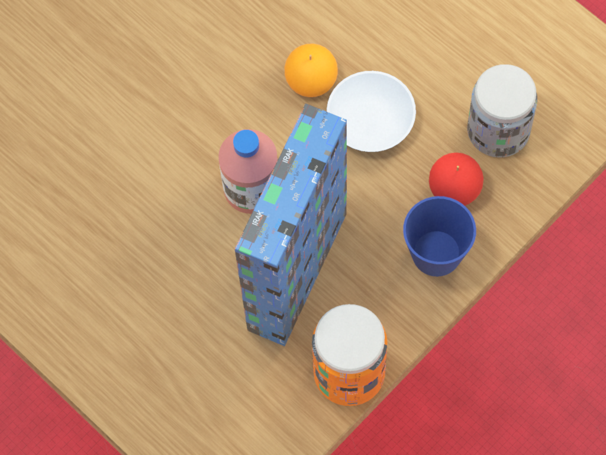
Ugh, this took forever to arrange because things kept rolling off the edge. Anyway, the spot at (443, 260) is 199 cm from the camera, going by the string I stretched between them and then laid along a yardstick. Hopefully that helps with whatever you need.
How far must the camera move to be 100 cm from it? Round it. 99 cm.
